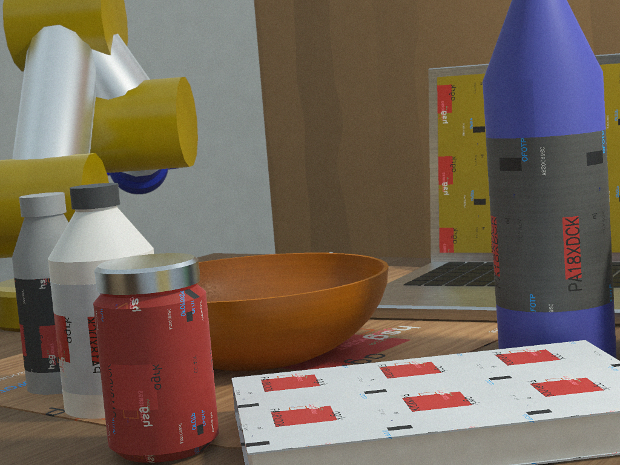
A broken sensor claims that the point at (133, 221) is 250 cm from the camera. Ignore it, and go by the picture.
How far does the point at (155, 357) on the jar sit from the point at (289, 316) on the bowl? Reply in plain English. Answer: Straight-line distance, the point at (289, 316) on the bowl to the point at (155, 357) on the jar: 15.9 cm.
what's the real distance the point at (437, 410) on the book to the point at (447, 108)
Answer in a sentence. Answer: Between the point at (437, 410) on the book and the point at (447, 108), the distance is 56.4 cm.
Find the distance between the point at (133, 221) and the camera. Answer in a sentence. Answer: The z-distance from the camera to the point at (133, 221) is 351 cm.
